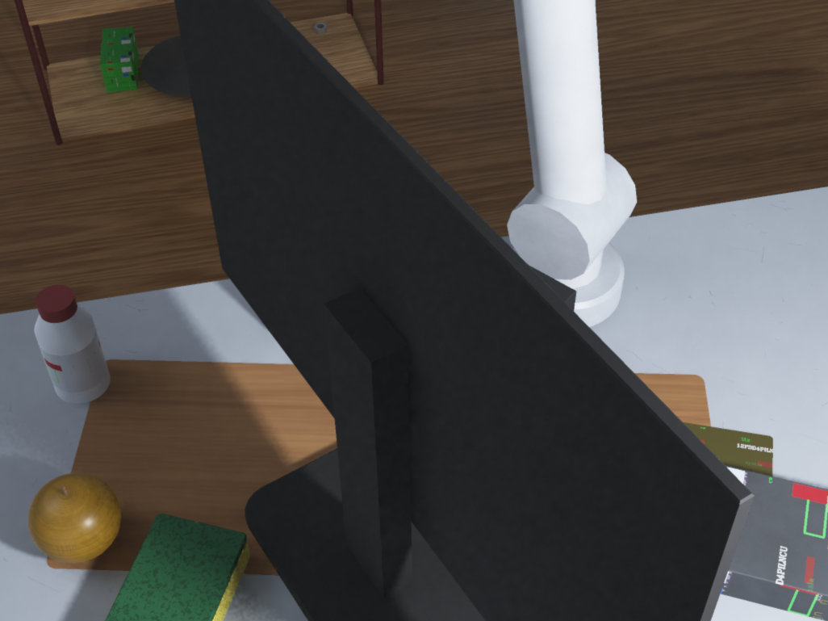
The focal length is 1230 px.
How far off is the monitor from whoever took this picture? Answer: 704 millimeters
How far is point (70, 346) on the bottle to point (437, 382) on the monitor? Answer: 410 millimeters
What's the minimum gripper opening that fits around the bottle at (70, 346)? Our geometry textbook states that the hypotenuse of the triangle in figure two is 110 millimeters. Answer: 46 millimeters
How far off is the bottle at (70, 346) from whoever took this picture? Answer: 988 millimeters
